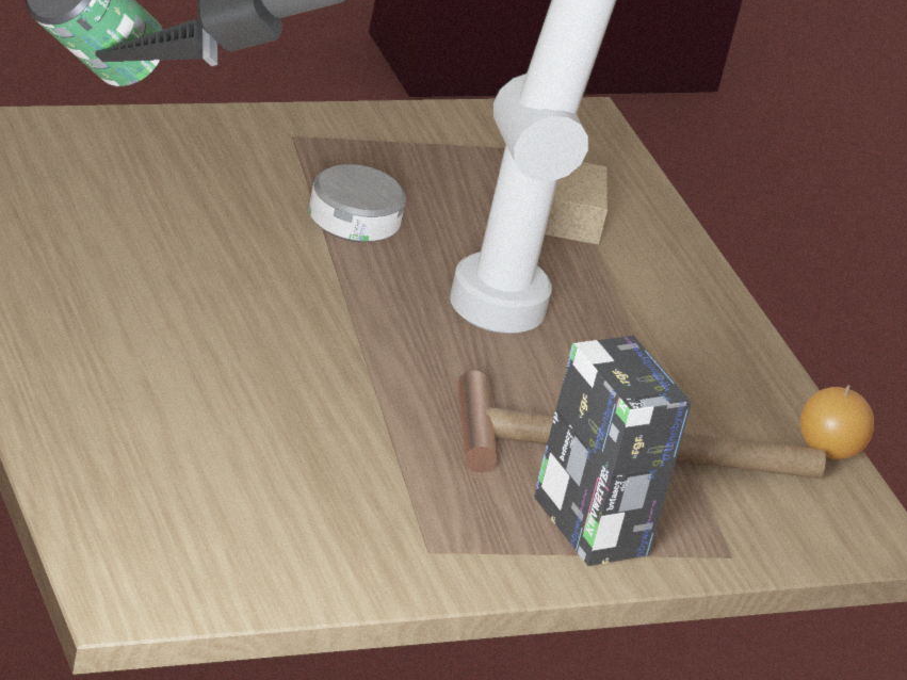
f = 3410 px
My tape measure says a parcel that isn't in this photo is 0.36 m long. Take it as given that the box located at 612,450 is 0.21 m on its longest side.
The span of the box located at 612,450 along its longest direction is 0.21 m.
